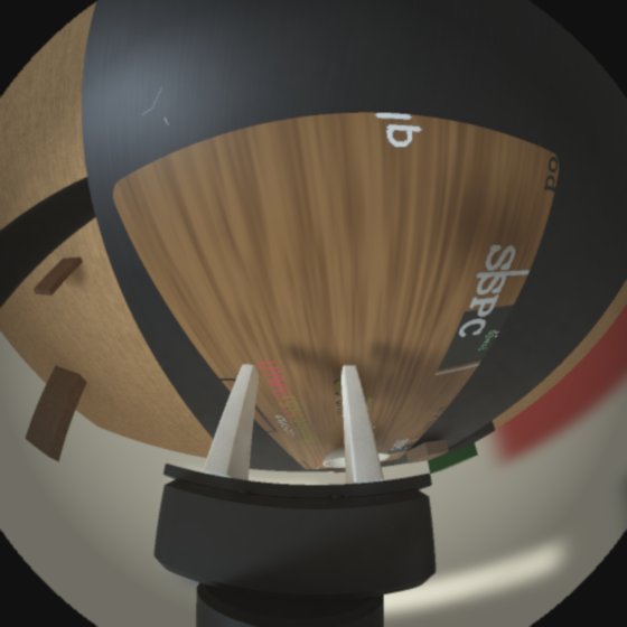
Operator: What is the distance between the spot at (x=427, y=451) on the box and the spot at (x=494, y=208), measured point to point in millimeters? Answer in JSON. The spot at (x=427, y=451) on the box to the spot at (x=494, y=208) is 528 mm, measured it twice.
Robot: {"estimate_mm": 528}
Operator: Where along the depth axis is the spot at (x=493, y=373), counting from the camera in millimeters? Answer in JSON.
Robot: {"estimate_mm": 247}
